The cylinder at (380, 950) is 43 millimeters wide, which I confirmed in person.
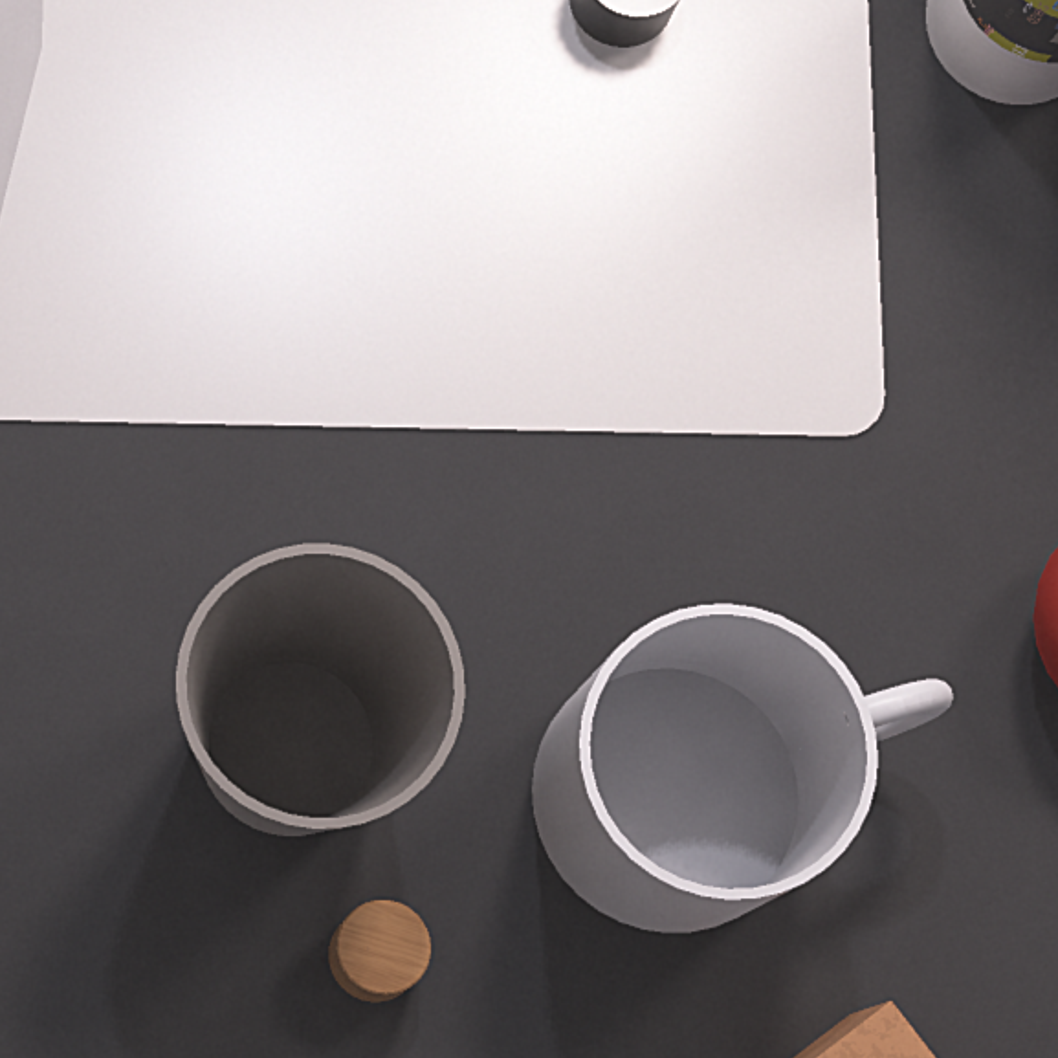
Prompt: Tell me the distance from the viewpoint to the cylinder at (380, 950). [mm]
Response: 1447 millimeters

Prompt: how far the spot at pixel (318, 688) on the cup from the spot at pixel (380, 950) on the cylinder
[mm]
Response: 125 millimeters

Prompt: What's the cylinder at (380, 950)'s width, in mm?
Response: 43 millimeters

